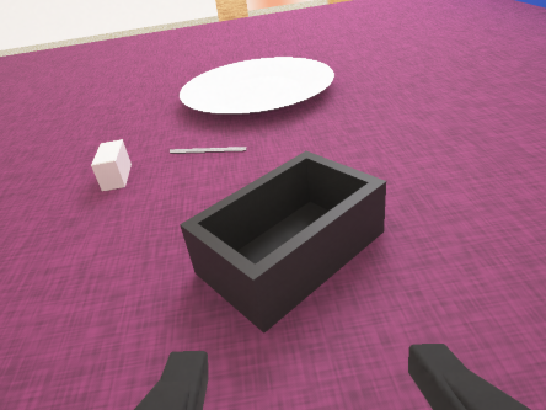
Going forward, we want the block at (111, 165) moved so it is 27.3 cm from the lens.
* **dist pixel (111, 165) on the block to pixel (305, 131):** 19.1 cm
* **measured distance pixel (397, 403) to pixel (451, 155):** 22.9 cm
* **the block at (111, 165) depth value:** 35.2 cm
